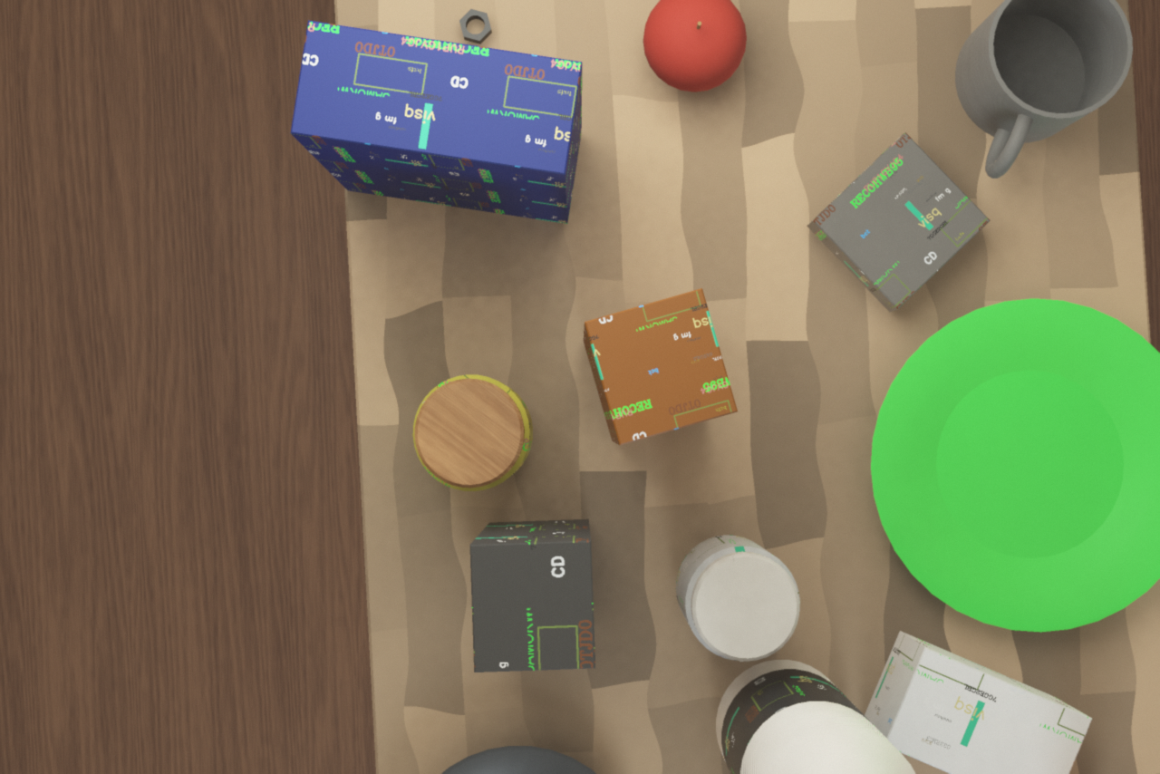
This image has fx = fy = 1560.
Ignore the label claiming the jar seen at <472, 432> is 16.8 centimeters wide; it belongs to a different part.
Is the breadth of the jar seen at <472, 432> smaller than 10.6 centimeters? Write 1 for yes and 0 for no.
1
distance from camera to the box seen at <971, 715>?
Roughly 96.2 centimeters.
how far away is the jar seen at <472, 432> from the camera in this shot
Roughly 94.2 centimeters.
